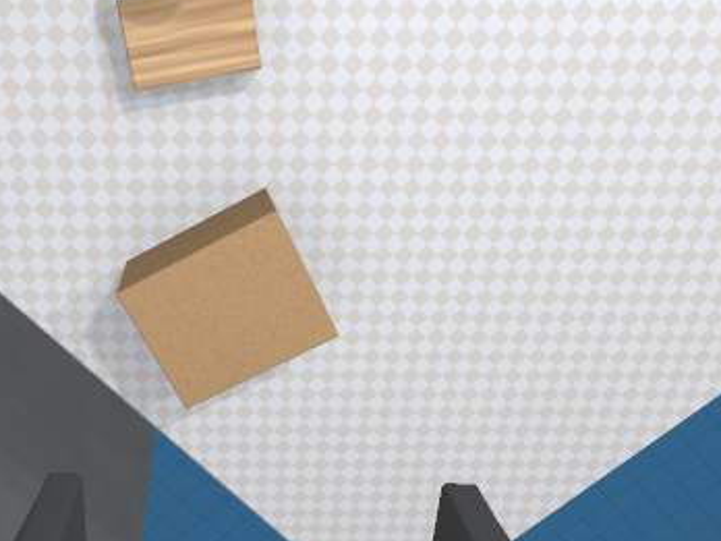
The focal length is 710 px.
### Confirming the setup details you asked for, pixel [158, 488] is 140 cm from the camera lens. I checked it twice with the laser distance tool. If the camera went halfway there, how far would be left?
70 cm

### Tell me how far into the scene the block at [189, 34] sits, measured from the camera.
36.1 cm

